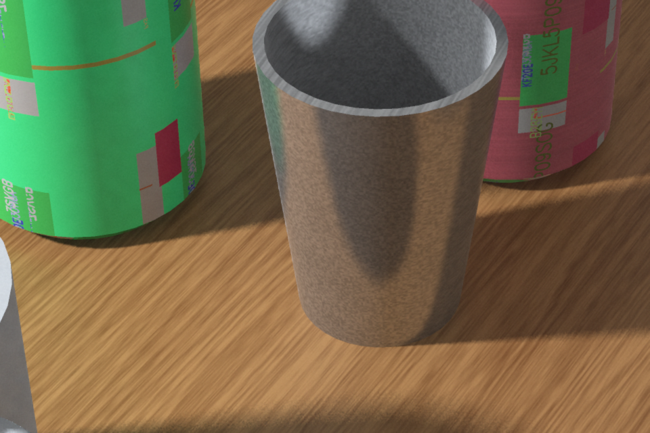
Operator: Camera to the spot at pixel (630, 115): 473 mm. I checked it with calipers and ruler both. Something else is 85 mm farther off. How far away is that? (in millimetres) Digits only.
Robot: 558
